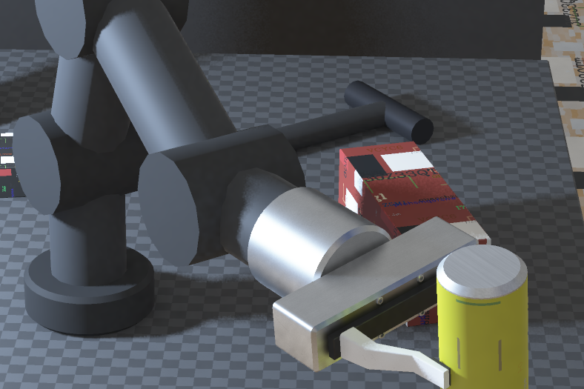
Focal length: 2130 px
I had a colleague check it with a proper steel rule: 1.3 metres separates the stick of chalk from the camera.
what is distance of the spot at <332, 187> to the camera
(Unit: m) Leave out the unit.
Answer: 1.94
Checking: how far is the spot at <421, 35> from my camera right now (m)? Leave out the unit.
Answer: 2.4
